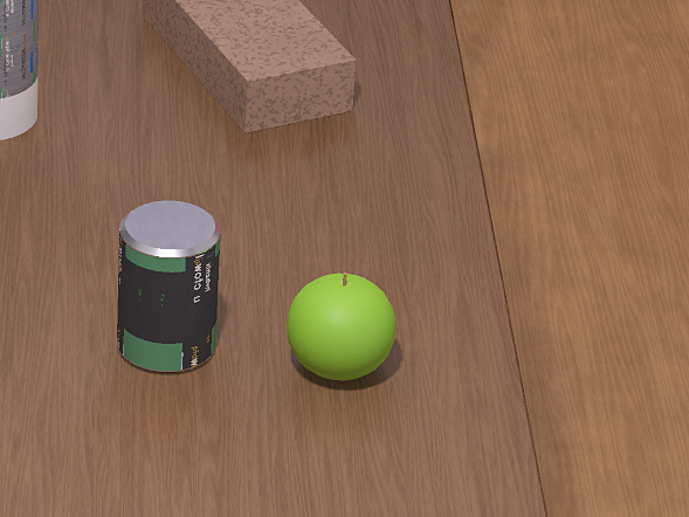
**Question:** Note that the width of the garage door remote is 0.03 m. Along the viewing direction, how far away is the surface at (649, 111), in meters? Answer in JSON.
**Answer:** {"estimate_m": 3.96}

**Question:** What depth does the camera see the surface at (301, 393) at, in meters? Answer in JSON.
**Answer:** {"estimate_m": 2.28}

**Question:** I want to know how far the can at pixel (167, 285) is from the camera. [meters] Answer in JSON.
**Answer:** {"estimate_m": 2.24}

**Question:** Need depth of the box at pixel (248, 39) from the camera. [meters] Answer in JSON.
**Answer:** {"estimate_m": 2.61}

